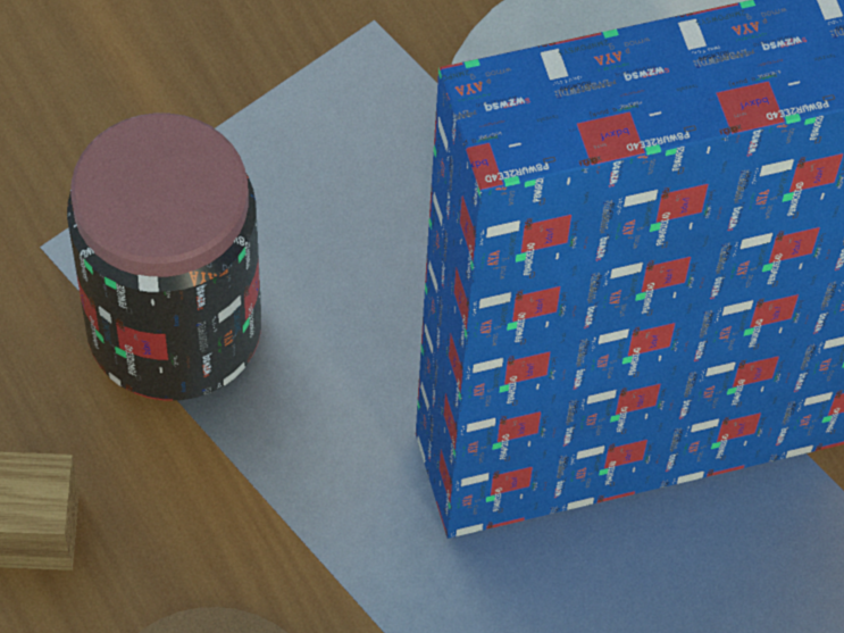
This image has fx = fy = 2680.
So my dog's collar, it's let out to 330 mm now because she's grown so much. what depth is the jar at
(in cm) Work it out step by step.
True size ≈ 7.9 cm
Endpoints: (74, 261), (257, 252)
Size in pixels = √((257 − 74)² + (261 − 252)²) = 183 px
Distance = focal length × true size ÷ size in pixels = 2680 × 7.9 ÷ 183 = 115.7 cm
